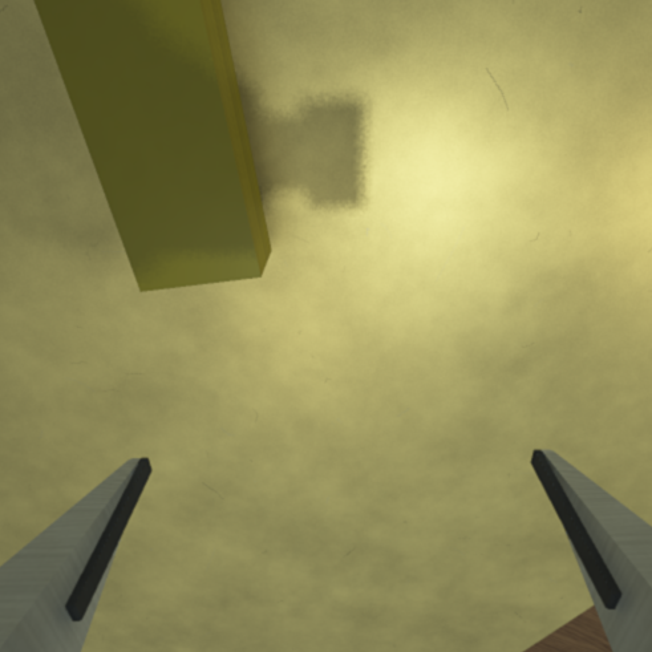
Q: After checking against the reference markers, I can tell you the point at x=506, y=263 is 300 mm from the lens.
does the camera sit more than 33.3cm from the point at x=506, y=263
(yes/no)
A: No
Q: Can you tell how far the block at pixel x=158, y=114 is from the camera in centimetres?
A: 22
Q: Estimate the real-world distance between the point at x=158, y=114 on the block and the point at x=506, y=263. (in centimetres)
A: 22.4
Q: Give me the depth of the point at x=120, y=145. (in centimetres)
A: 22.6
